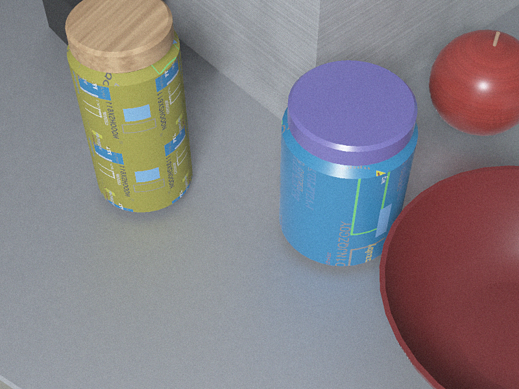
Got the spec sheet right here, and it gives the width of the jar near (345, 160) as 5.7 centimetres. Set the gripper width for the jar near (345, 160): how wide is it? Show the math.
Physical size = 5.7 cm (from the question)
So the width is 5.7 cm.
